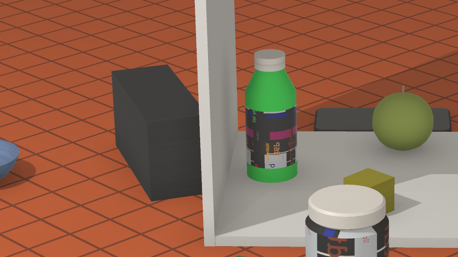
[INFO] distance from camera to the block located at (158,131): 5.4 feet
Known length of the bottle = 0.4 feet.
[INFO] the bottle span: 0.4 feet
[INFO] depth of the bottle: 5.1 feet
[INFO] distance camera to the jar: 4.3 feet
